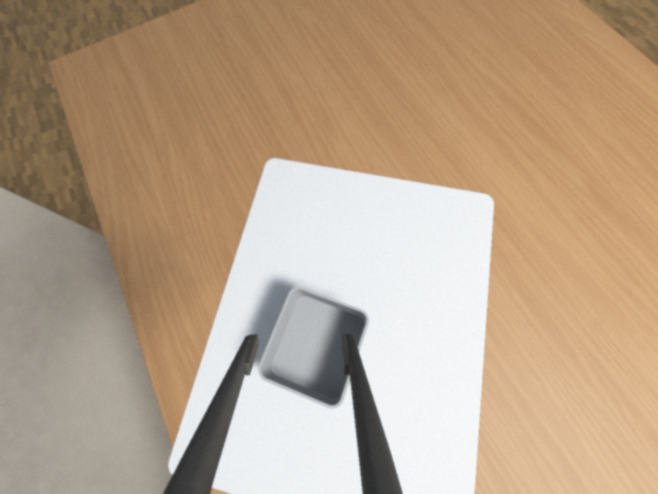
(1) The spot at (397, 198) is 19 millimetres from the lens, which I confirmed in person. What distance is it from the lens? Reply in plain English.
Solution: I think there's been a mix-up: it looks like 453 millimetres, not 19 millimetres.
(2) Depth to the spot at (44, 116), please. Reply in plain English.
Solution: About 1735 millimetres from the camera.
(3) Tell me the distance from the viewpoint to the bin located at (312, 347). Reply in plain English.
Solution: Maybe 390 millimetres.
